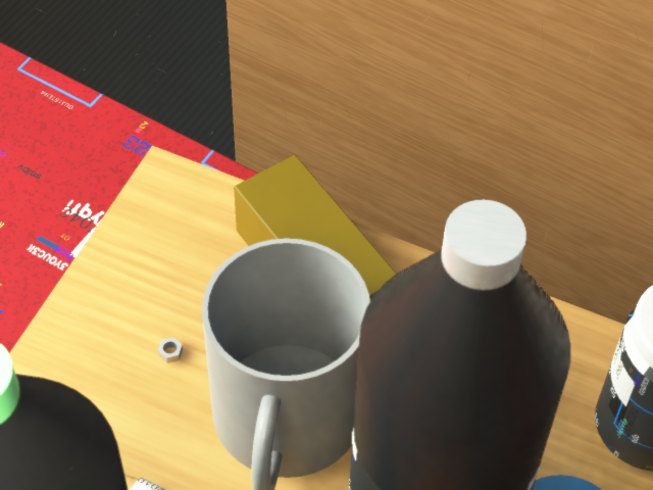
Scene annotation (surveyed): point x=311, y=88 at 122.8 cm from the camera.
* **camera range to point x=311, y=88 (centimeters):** 122.8
